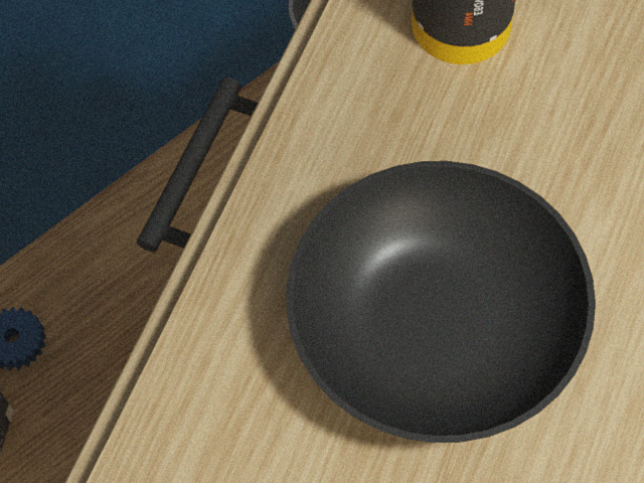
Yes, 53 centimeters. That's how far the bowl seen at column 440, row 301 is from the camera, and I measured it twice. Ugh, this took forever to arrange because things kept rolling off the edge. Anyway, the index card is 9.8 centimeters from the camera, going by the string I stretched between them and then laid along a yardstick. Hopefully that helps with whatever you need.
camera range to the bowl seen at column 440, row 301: 53 centimeters
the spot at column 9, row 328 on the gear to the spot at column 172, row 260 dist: 11 centimeters
